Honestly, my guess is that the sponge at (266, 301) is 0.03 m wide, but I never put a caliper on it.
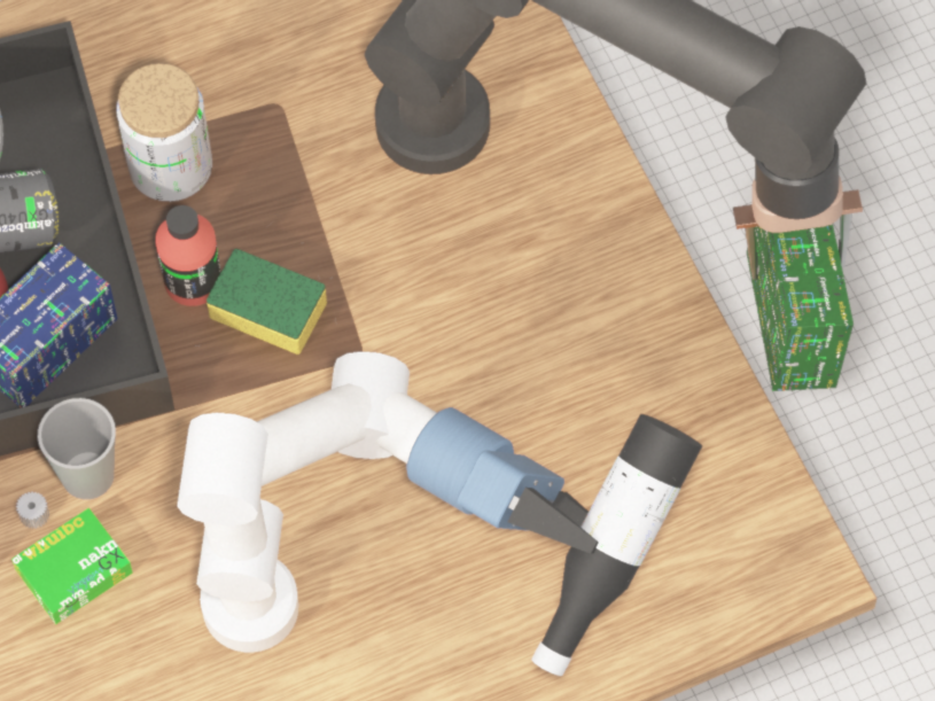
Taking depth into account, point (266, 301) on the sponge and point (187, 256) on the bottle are 0.09 m apart.
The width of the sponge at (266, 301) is 0.07 m.
